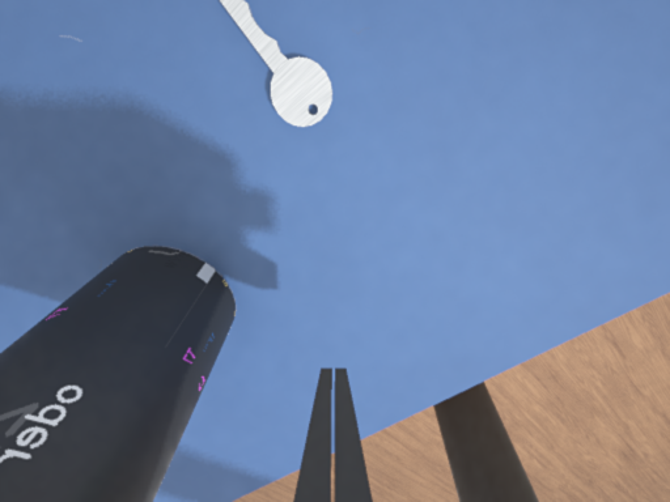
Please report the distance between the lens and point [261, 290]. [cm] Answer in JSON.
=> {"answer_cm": 16.3}
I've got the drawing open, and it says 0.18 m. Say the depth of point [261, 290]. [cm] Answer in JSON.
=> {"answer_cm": 18}
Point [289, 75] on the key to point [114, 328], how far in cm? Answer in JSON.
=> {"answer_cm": 11.8}
